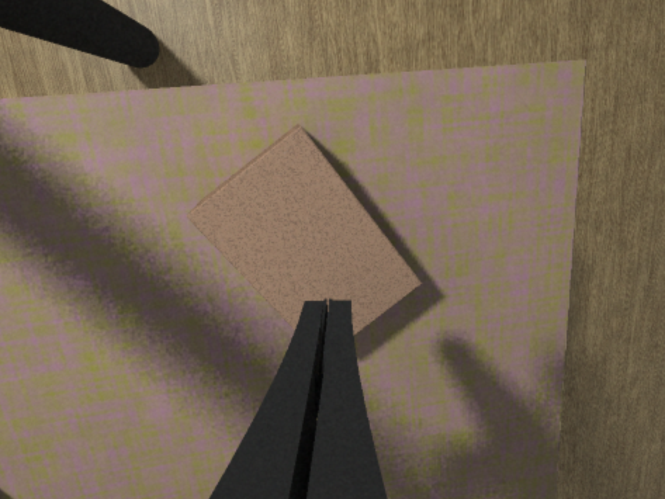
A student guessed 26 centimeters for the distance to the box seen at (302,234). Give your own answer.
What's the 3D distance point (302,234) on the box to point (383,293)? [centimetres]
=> about 5.9 centimetres
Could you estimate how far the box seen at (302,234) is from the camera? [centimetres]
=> about 23.6 centimetres
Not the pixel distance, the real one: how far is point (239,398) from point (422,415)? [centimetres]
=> about 14 centimetres
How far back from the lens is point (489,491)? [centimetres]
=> about 37 centimetres
